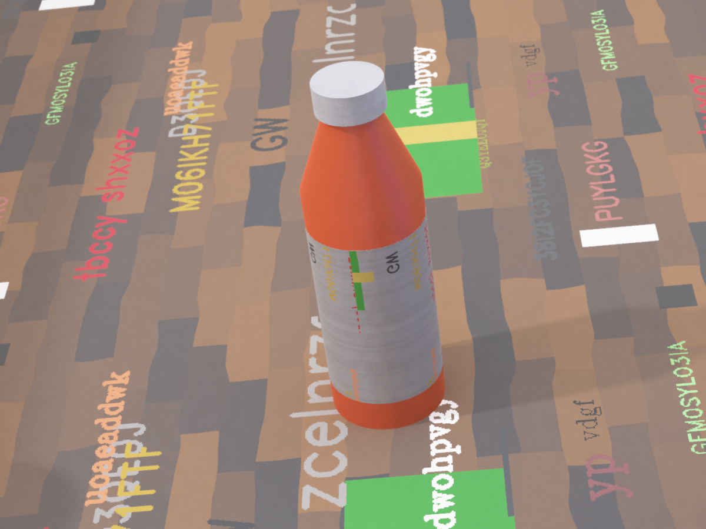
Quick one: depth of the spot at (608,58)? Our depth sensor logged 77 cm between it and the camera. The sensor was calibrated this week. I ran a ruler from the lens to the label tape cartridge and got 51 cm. It's 77 cm, as stated.
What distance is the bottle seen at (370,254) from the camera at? Depth: 53.4 cm.
